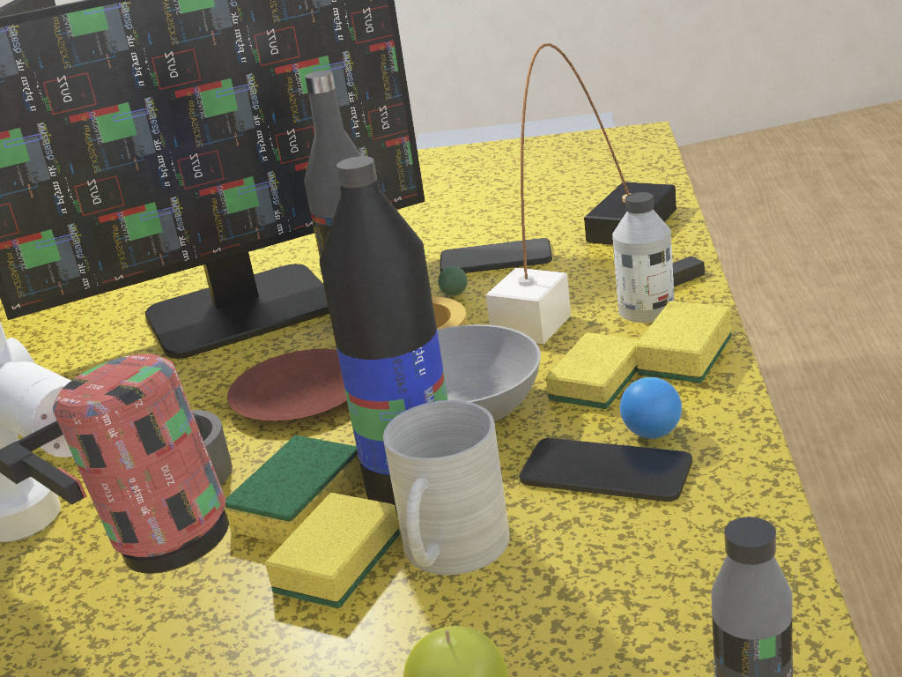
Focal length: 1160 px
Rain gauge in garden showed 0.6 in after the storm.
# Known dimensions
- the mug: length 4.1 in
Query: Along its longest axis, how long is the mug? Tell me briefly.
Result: Using the given value, 4.1 in.
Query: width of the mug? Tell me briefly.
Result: 2.5 in wide.
